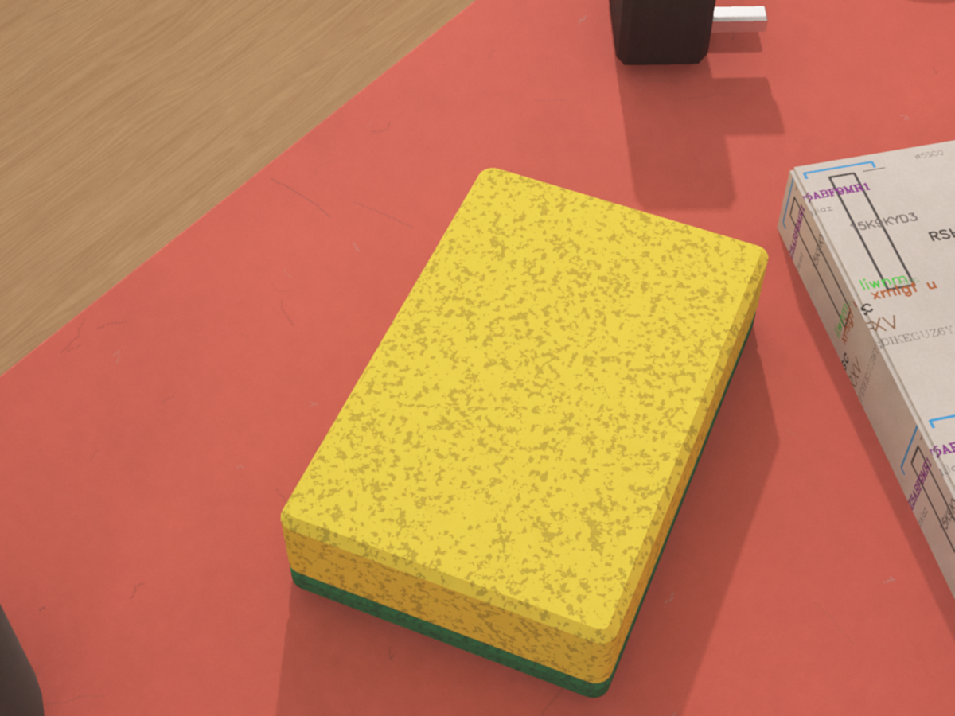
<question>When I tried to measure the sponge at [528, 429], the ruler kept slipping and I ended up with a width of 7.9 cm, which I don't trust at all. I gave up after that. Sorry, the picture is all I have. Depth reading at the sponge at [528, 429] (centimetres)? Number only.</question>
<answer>33.2</answer>
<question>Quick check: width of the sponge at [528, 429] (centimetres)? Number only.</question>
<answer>7.6</answer>
